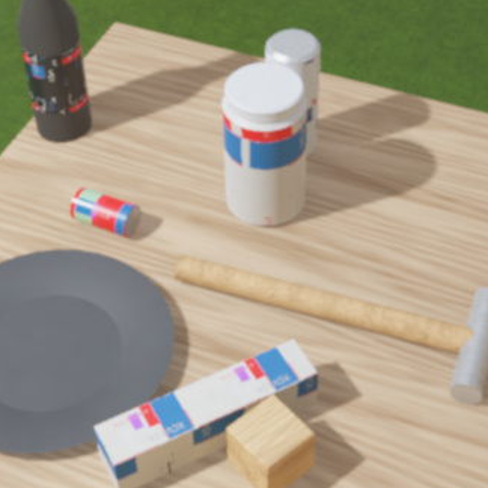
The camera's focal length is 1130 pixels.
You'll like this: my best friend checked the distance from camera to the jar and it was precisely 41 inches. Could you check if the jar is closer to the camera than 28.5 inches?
no
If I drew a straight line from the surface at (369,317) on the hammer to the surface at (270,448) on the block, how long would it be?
Going straight from the surface at (369,317) on the hammer to the surface at (270,448) on the block covers 7 inches.
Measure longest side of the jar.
The span of the jar along its longest direction is 6.4 inches.
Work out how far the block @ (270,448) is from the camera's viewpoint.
The z-distance from the camera to the block @ (270,448) is 34.5 inches.
